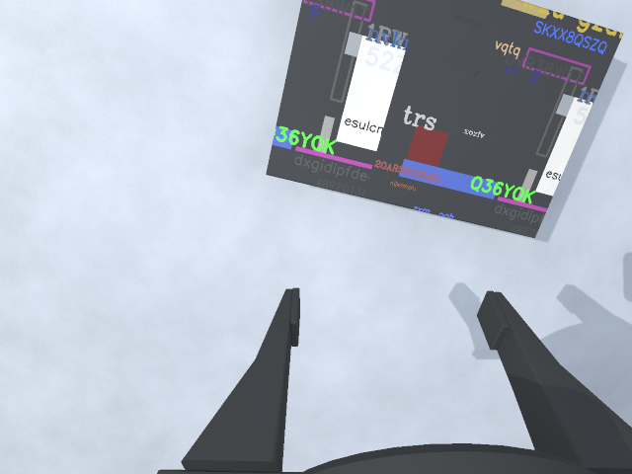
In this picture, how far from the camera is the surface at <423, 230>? 10.1 inches or so.
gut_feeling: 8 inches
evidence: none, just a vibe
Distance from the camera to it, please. 10.1 inches or so.
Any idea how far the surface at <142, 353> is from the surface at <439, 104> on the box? ~10.1 inches
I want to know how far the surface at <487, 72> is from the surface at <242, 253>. It comes to 7 inches.
